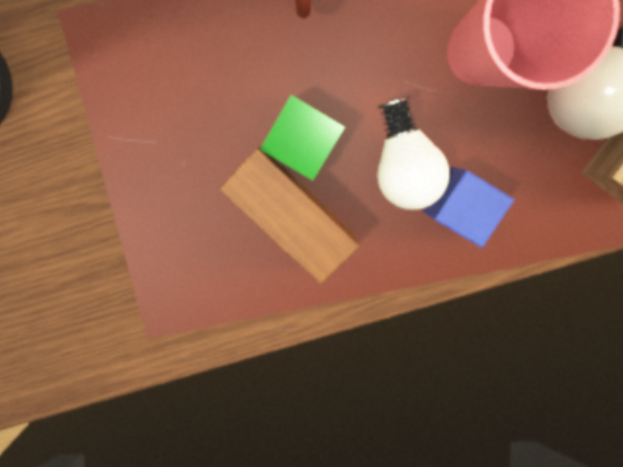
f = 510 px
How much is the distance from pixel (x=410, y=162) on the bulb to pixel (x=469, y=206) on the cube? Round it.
6 cm
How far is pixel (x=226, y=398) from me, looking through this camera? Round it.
109 cm
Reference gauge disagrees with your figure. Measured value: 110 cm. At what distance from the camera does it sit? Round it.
110 cm
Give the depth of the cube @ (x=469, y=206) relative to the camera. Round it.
39 cm
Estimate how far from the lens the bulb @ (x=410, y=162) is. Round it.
37 cm
